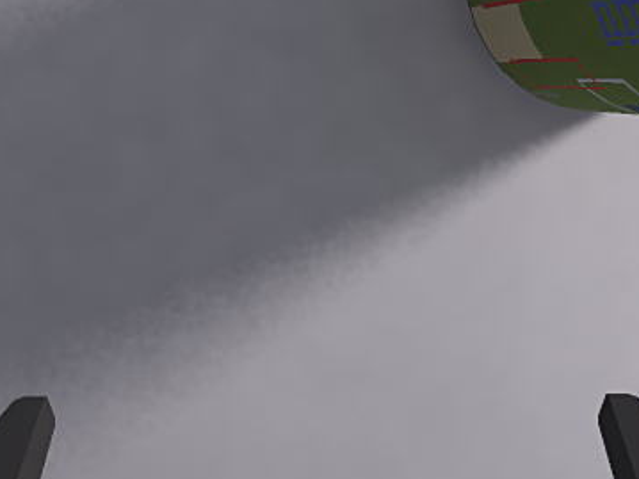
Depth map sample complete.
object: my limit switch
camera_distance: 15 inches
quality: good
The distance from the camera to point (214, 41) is 7.3 inches.
